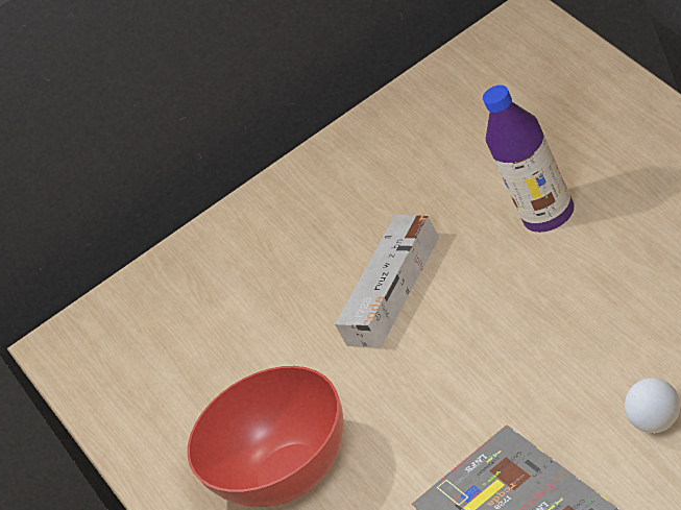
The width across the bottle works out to 0.06 meters.
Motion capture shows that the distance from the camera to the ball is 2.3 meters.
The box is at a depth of 2.58 meters.
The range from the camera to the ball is 2.3 meters.
